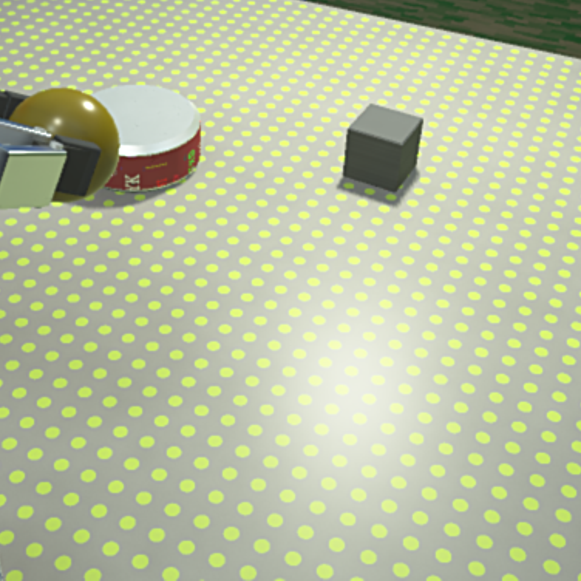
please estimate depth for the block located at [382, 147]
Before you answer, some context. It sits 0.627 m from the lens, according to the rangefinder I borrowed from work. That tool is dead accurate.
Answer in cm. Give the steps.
Depth = 62.7 cm, as given
There's nothing to calculate: the depth is 62.7 cm.
